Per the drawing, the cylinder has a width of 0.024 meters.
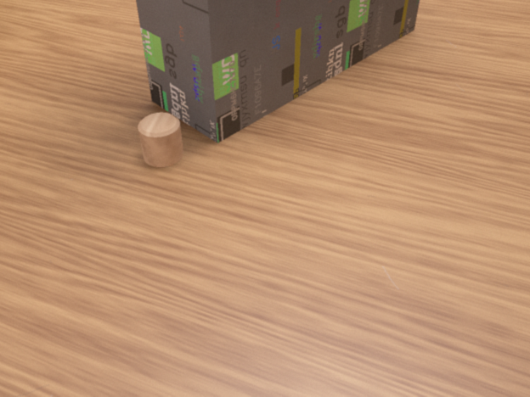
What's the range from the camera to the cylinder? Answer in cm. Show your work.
True size = 2.4 cm (from the question)
Endpoints: (141, 142), (181, 137)
Size in pixels = √((181 - 141)² + (142 - 137)²) = 40 px
Focal length ≈ 530 px
Depth = focal length · true size / size in pixels = 530 · 2.4 / 40 = 31.8 cm
